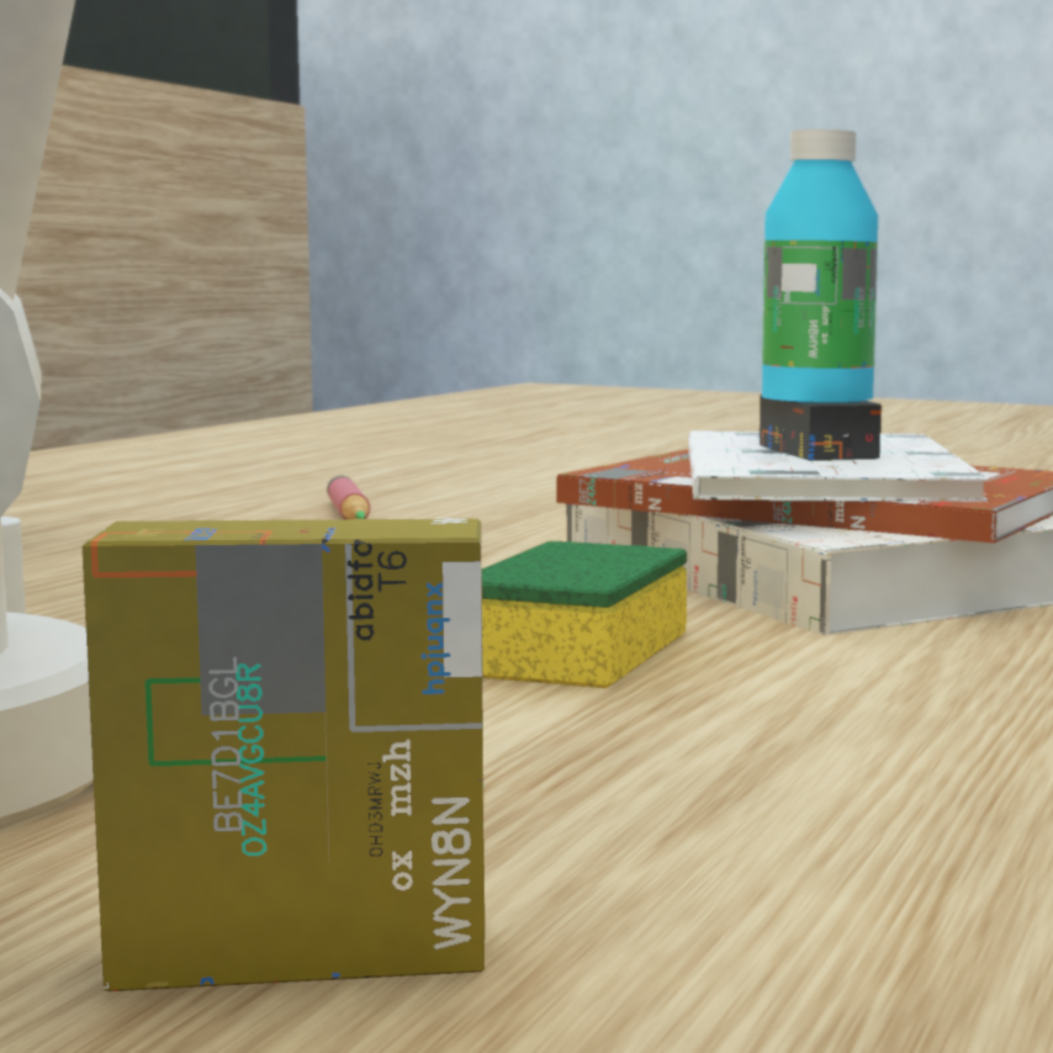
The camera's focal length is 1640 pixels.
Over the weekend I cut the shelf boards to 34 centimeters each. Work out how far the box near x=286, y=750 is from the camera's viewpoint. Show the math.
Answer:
Real size ≈ 7.3 cm
Edge pixels: (93, 757), (482, 740)
Size in pixels = sqrt((482 - 93)^2 + (757 - 740)^2) = 389 px
Distance = focal length * real size / size in pixels = 1640 * 7.3 / 389 = 30.8 cm
